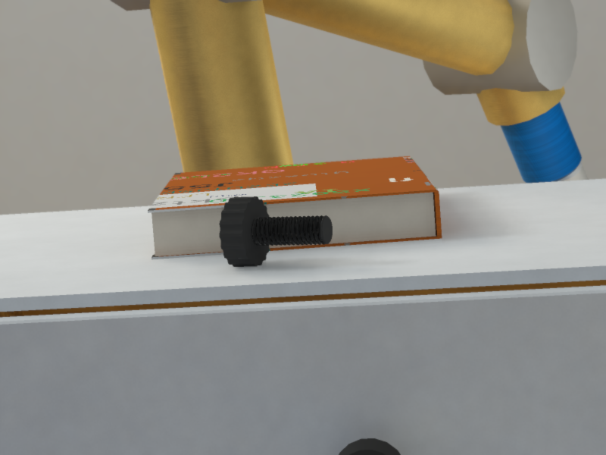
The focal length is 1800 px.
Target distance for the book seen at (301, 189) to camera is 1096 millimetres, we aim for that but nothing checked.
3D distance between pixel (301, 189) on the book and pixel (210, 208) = 57 millimetres.
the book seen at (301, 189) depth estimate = 826 millimetres.
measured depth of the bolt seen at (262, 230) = 734 millimetres.
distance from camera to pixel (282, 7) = 1294 millimetres.
